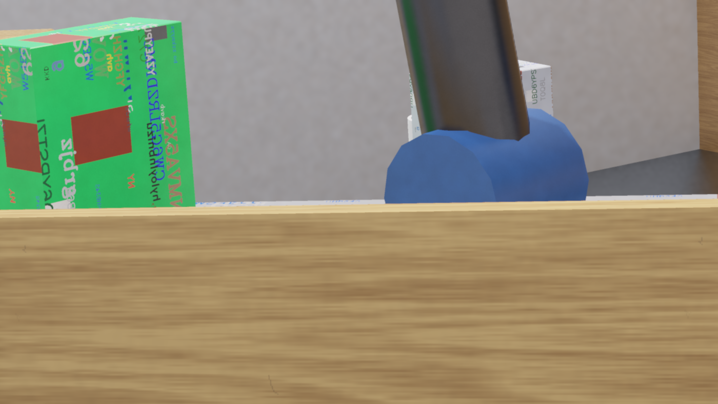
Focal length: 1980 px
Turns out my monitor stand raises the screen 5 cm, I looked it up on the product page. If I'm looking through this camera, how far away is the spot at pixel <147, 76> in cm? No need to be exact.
155 cm
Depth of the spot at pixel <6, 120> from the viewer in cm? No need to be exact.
151 cm
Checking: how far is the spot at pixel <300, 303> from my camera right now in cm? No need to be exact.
112 cm
